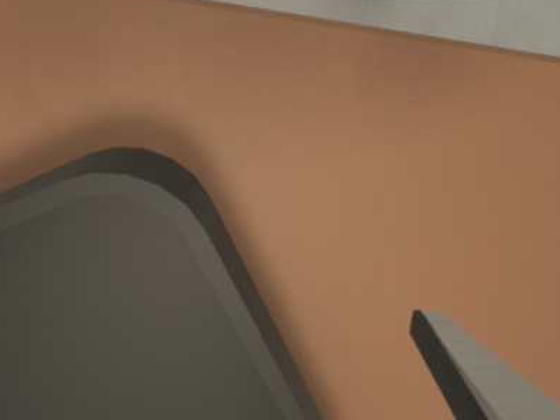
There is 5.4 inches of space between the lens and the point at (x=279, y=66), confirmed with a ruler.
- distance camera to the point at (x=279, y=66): 5.4 inches
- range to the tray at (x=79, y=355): 7 inches
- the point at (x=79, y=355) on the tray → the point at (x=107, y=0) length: 5.3 inches
